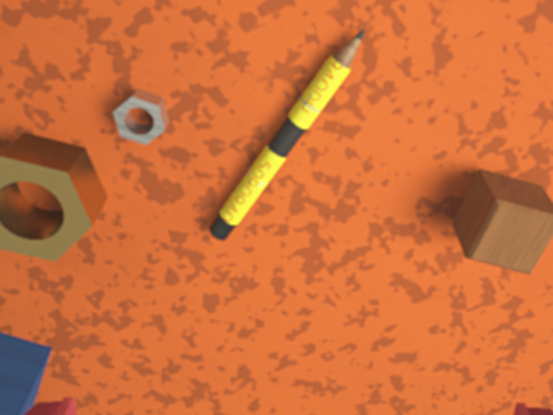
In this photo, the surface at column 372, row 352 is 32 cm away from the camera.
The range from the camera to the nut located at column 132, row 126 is 25.4 cm.
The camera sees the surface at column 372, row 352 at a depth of 32 cm.
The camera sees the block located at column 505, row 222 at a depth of 24.4 cm.
